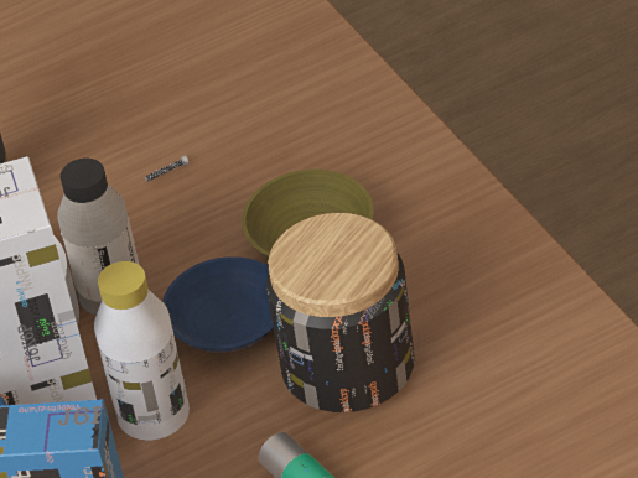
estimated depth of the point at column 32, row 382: 4.9 ft
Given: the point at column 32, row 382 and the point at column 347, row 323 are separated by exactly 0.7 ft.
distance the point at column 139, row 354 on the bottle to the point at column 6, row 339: 0.3 ft
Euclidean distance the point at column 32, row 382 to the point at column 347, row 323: 0.7 ft
